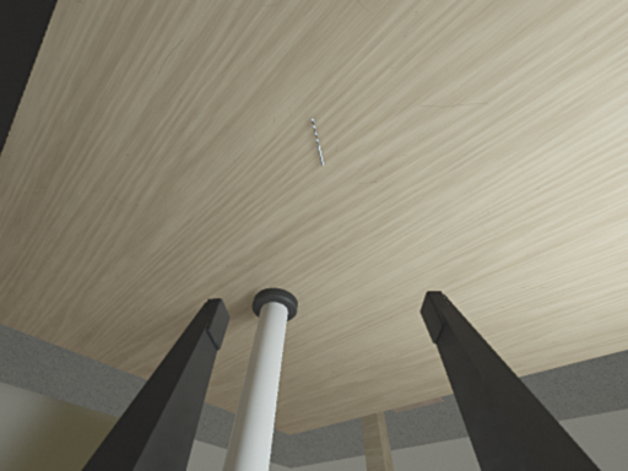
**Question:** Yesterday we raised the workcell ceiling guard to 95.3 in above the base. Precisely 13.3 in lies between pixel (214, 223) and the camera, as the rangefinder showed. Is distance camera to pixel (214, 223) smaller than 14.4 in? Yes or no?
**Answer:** Yes

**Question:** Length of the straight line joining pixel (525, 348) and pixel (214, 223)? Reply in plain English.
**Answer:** The vector from pixel (525, 348) to pixel (214, 223) has a length of 25.7 in.

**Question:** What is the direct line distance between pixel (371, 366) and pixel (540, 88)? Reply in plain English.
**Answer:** Measured in 3D, the distance from pixel (371, 366) to pixel (540, 88) is 22.1 in.

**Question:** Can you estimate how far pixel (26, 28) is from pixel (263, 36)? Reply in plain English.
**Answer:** The Euclidean distance from pixel (263, 36) to pixel (26, 28) measures 23.1 in.

